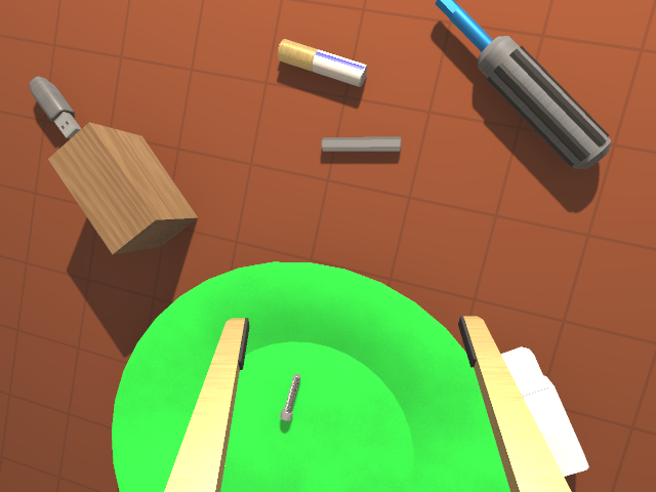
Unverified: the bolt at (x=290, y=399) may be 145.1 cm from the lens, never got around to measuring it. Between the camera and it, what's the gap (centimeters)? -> 23.5
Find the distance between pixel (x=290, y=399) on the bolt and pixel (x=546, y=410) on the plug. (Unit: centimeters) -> 12.3
